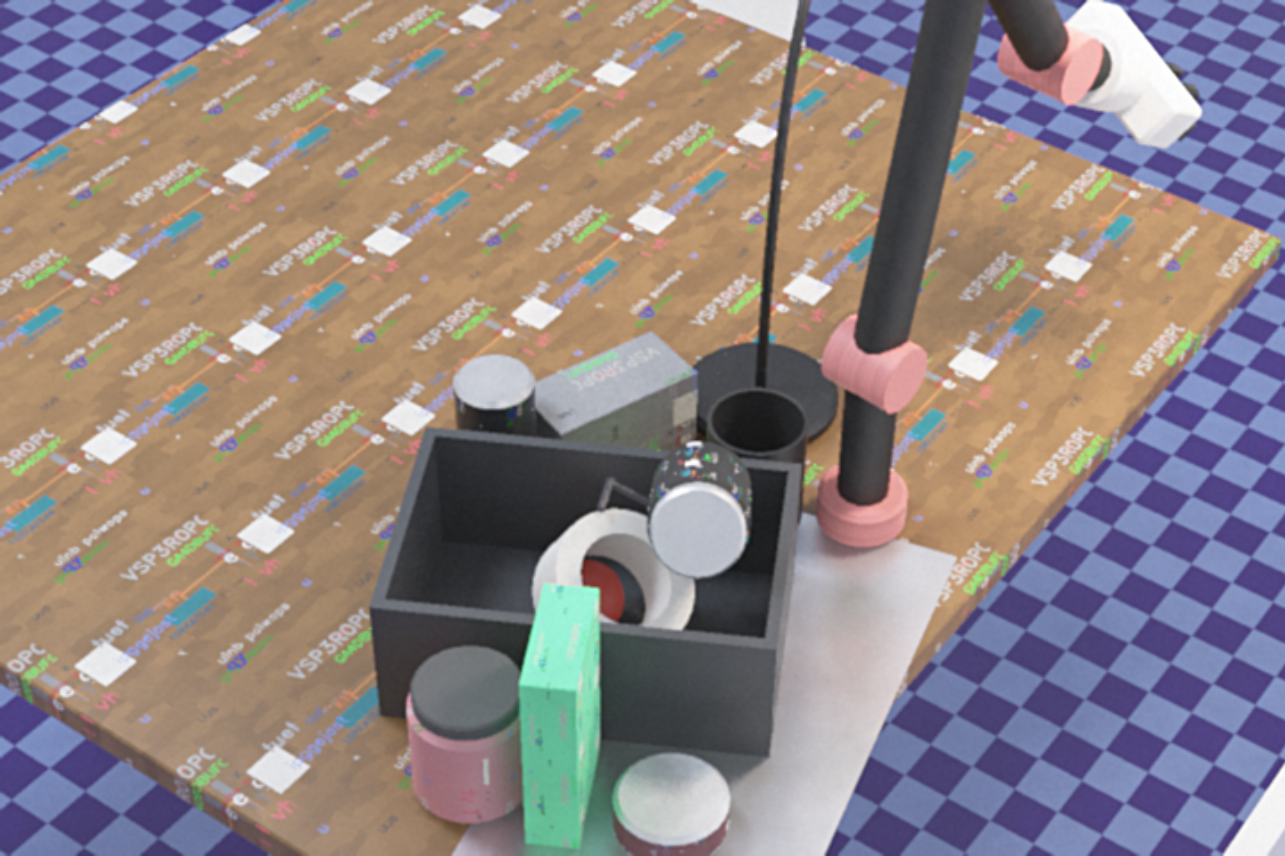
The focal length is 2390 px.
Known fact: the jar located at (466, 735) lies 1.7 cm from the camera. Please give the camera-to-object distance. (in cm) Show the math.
1.7 cm can't be right, so I'll go by the picture.
Physical size ~ 7.8 cm
Opposite edges: (409, 736), (520, 733)
Size in pixels = sqrt((520 - 409)**2 + (736 - 733)**2) = 111 px
Distance from the camera = focal length * physical size / size in pixels = 2390 * 7.8 / 111 = 167.9 cm
